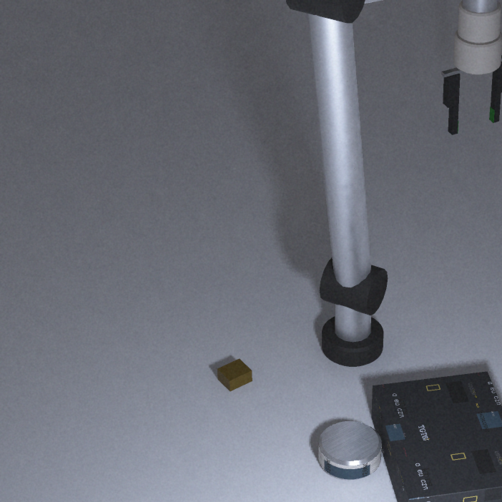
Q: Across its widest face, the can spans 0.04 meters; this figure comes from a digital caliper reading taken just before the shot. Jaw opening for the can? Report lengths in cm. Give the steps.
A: Real span = 4.0 cm, as given
There's nothing to calculate: the width is 4.0 cm.
